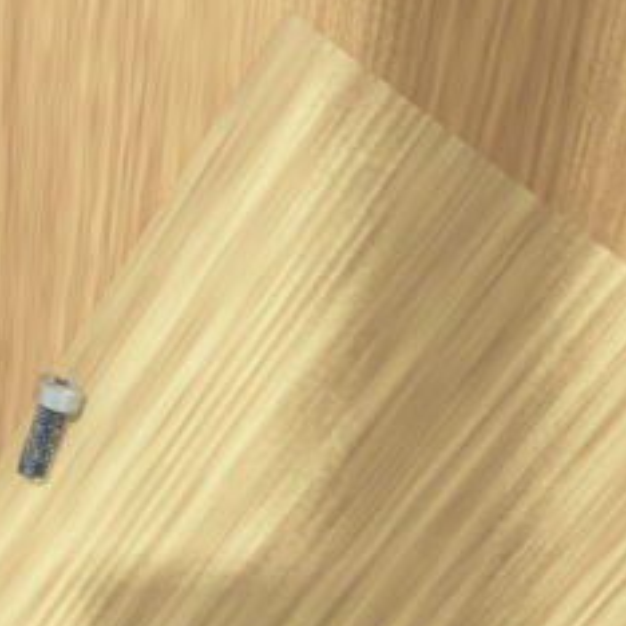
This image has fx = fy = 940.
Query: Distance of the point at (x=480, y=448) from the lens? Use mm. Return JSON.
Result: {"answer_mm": 262}
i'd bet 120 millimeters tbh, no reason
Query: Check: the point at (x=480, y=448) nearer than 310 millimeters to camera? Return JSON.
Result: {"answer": true}
